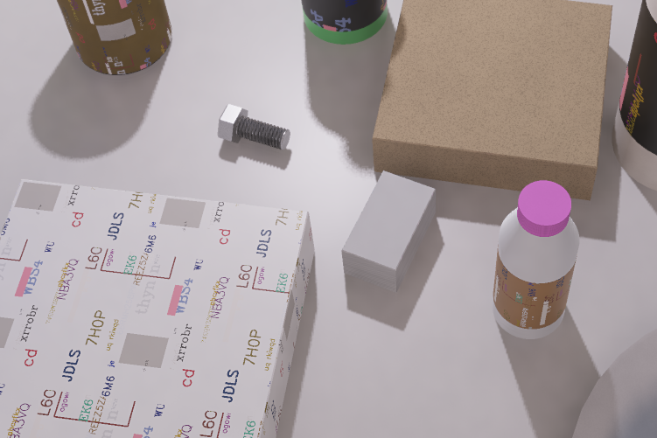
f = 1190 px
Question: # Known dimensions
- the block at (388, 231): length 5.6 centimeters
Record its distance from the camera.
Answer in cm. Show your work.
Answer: Physical span ~ 5.6 cm (your figure)
Edge pixels: (364, 280), (412, 181)
Span in pixels = sqrt((412 - 364)**2 + (280 - 181)**2) = 110 px
Distance = focal length * physical span / span in pixels = 1190 * 5.6 / 110 = 60.6 cm
